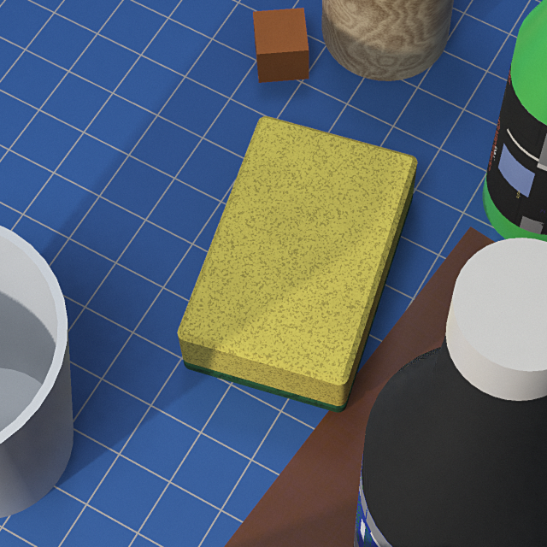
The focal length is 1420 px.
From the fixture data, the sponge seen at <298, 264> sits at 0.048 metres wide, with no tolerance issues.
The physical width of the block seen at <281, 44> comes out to 0.015 metres.
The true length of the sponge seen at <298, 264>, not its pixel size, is 0.075 metres.
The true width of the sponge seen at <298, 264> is 0.048 metres.
